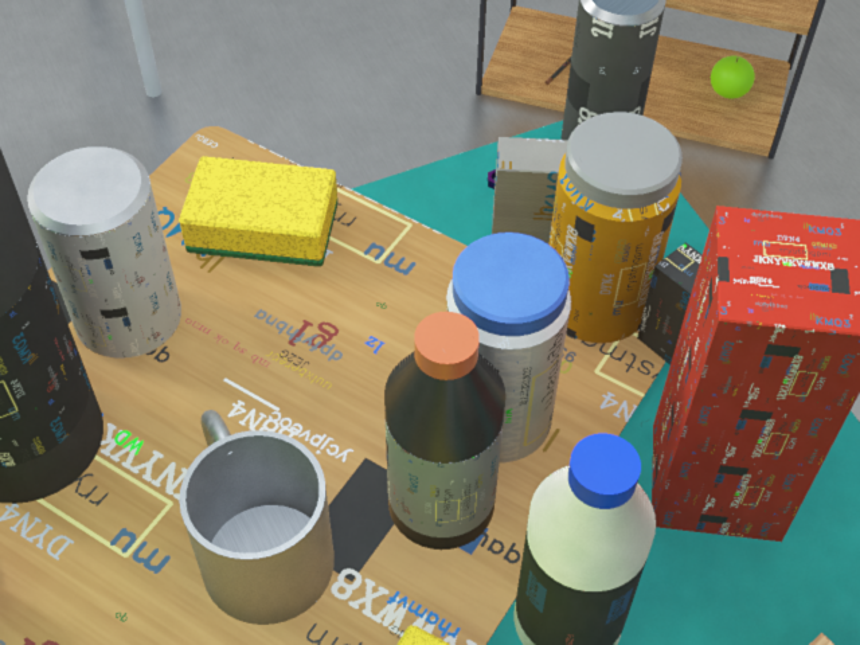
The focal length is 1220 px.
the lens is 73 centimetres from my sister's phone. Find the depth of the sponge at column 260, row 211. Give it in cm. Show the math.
Real span ≈ 9.5 cm
Endpoints: (185, 203), (333, 219)
Span in the image = sqrt((333 - 185)^2 + (219 - 203)^2) = 149 px
Depth = focal length * real span / span in the image = 1220 * 9.5 / 149 = 77.8 cm
